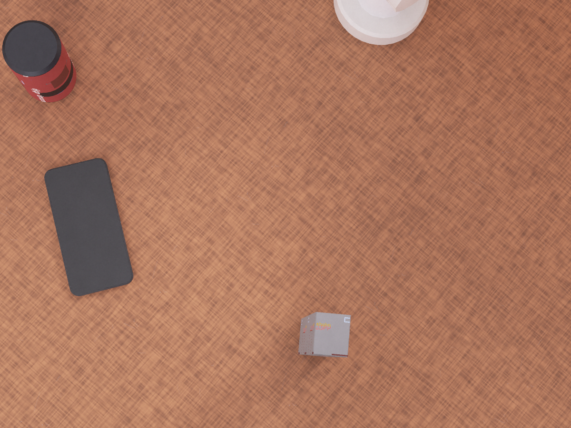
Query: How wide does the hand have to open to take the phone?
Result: Roughly 7.8 cm.
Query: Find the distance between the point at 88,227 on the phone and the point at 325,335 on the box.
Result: Roughly 35.4 cm.
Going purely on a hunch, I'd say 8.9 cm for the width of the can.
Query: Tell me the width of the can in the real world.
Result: Roughly 6.3 cm.
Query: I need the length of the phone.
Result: Roughly 16.1 cm.
